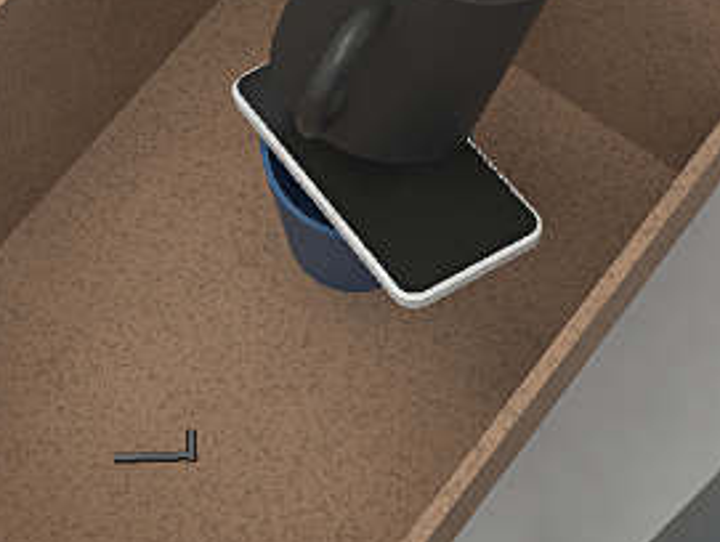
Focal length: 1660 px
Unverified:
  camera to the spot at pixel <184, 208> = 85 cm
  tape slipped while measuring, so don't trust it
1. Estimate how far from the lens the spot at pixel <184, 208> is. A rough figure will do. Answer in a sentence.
The camera depth at the spot at pixel <184, 208> is 80 cm.
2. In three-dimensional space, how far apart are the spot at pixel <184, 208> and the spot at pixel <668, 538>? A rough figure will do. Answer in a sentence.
Taking depth into account, the spot at pixel <184, 208> and the spot at pixel <668, 538> are 41 cm apart.
